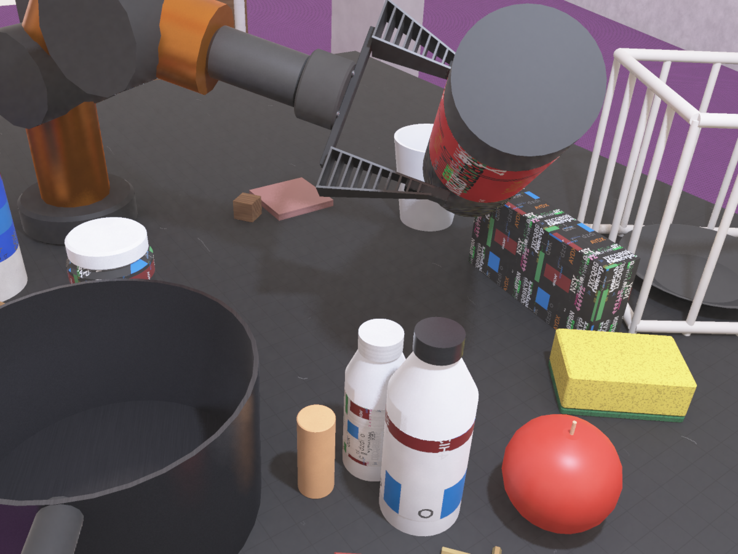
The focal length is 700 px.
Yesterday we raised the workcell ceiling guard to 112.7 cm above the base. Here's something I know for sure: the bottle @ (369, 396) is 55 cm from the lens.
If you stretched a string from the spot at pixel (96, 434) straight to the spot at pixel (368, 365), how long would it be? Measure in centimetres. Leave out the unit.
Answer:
26.5
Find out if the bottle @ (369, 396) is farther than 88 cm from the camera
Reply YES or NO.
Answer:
NO
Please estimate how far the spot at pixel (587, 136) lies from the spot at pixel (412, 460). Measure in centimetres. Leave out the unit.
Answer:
315.7
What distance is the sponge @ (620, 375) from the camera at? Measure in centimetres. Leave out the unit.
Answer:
65.8
